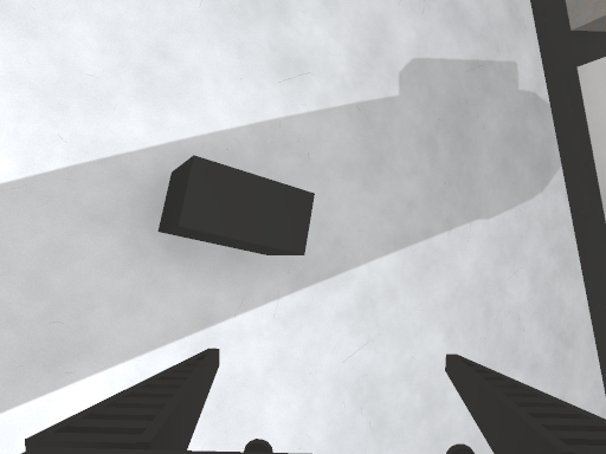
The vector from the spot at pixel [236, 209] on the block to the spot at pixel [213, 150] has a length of 7 centimeters.
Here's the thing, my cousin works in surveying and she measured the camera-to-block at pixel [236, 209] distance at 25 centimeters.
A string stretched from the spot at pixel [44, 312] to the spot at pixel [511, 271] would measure 46 centimeters.
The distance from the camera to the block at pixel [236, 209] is 25 centimeters.
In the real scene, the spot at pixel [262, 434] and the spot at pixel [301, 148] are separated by 23 centimeters, point to point.
